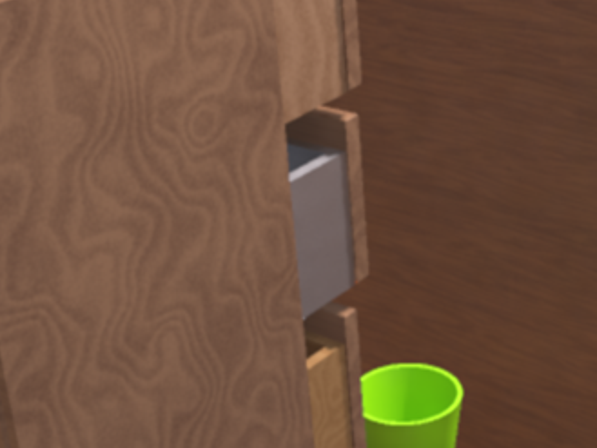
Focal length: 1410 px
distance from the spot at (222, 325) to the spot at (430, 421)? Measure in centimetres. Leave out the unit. 35.1
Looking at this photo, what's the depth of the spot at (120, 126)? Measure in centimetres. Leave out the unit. 67.4
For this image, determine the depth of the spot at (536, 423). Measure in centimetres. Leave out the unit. 138.9
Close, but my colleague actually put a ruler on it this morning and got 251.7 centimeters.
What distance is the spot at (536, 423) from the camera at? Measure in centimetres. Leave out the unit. 251.7
